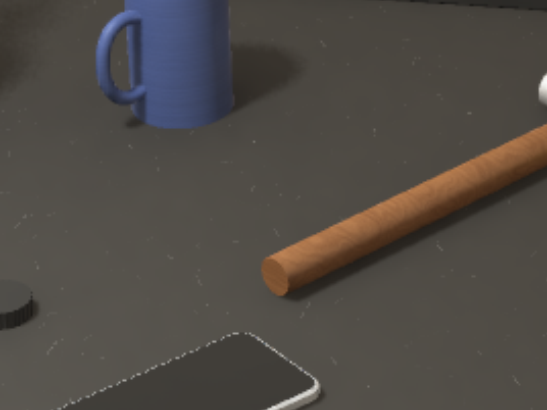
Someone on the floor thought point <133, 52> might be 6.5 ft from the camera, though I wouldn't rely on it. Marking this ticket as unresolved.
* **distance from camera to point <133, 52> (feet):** 5
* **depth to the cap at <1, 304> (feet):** 4.4
